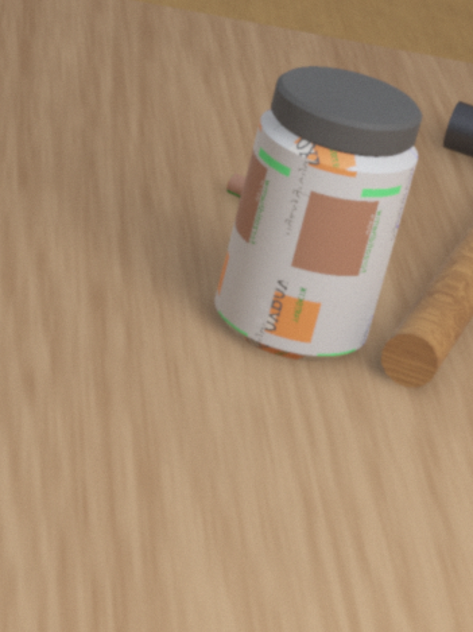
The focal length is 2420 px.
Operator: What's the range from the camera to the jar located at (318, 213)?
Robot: Approximately 100.3 cm.
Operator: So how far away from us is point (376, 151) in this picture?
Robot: About 99.6 cm from the camera.
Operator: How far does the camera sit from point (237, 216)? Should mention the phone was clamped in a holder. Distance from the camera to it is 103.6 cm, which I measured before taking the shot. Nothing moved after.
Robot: It's 103.6 cm, as stated.
